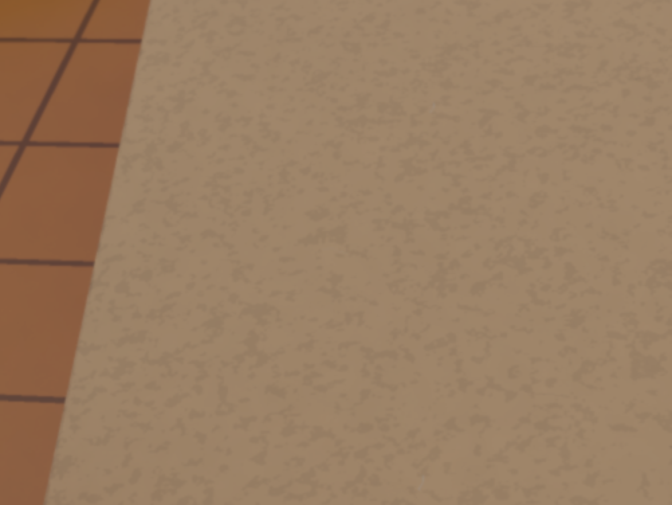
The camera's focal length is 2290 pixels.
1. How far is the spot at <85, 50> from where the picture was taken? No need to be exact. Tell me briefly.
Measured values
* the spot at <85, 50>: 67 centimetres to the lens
It's 67 centimetres.
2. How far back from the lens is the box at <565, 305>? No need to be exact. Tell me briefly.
The depth is 50 centimetres.
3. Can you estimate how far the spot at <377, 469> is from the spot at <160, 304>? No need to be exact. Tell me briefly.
Straight line: 8 centimetres.
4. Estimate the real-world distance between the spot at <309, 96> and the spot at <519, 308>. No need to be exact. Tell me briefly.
Straight line: 10 centimetres.
